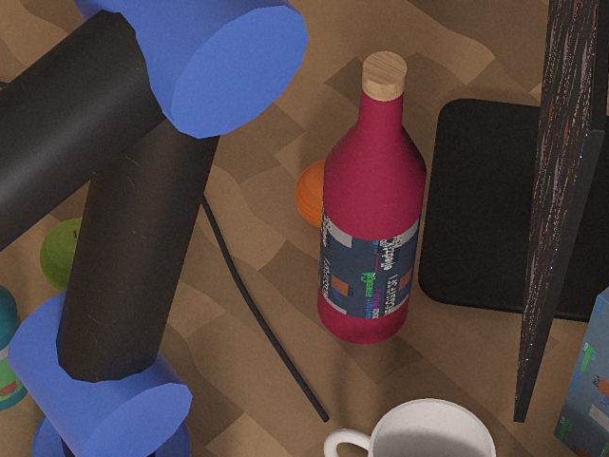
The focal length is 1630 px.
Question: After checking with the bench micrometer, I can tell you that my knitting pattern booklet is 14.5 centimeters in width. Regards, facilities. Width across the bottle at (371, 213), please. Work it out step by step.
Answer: Distance ≈ 120.6 cm
Edge pixels: (323, 194), (422, 200)
Size in pixels = √((422 − 323)² + (200 − 194)²) = 99 px
Real size = distance × size in pixels ÷ focal length = 120.6 × 99 ÷ 1630 = 7.3 cm
